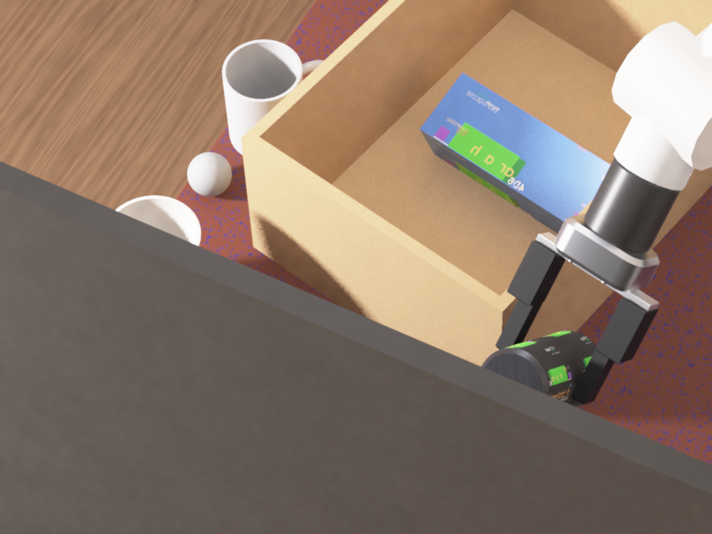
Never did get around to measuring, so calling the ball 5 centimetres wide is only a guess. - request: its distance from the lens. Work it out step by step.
Actual size ≈ 4.2 cm
Endpoints: (189, 184), (228, 164)
Apparent size = √((228 − 189)² + (184 − 164)²) = 44 px
Focal length ≈ 2490 px
Depth = focal length × actual size ÷ apparent size = 2490 × 4.2 ÷ 44 = 237.7 cm
